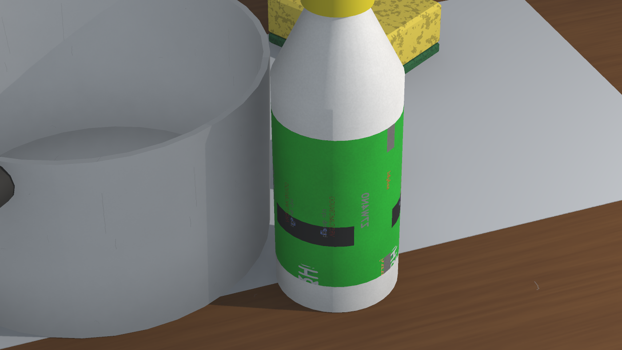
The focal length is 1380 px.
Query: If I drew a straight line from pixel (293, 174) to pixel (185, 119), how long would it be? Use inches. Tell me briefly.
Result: 6 inches
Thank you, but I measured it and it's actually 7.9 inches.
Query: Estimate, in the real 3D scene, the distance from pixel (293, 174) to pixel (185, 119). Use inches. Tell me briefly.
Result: 7.9 inches, as you mentioned.
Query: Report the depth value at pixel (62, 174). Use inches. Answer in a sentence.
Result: That's 28.5 inches.
